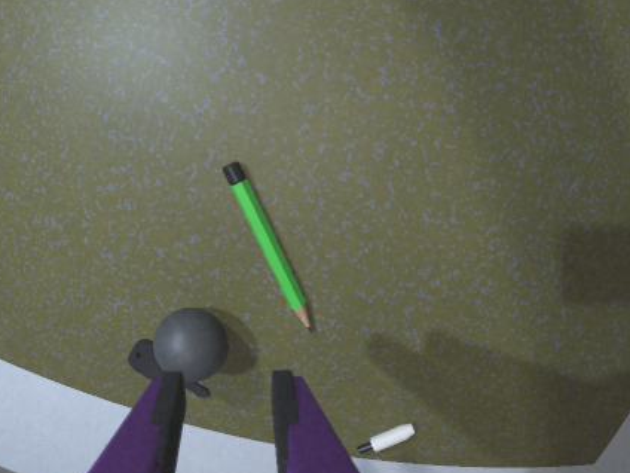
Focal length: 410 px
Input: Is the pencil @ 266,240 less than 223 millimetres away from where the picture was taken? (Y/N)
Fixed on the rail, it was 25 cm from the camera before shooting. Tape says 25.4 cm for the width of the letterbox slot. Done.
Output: N
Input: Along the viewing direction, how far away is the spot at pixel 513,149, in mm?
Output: The camera is 240 millimetres from the spot at pixel 513,149.
